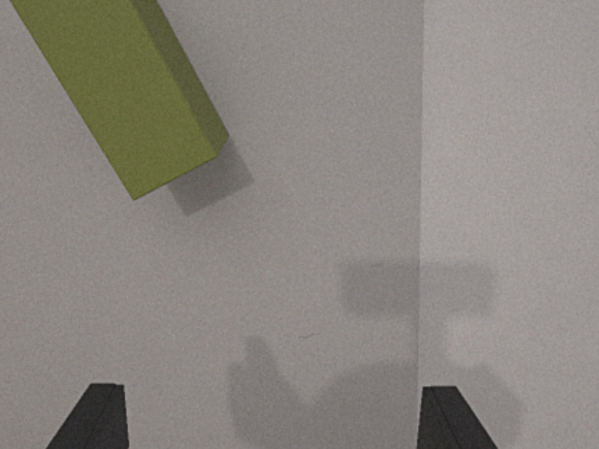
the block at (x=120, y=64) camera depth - 199 millimeters
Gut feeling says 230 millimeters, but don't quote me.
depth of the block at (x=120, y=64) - 199 millimeters
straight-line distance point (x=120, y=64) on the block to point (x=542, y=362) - 256 millimeters
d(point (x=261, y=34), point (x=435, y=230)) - 124 millimeters
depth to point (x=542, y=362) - 307 millimeters
